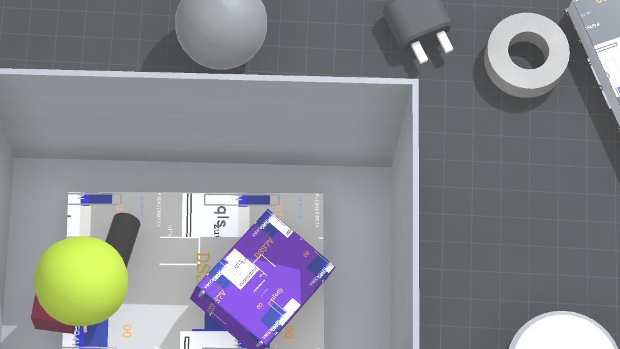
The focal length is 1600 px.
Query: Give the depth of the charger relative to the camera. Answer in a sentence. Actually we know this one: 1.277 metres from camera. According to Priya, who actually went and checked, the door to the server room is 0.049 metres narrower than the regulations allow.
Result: That's given as 1.277 metres.
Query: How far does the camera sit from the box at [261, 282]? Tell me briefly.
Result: Depth: 1.184 metres.
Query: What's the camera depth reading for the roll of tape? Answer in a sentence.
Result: That's 1.284 metres.
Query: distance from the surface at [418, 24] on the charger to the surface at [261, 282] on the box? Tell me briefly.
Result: Straight line: 0.258 metres.
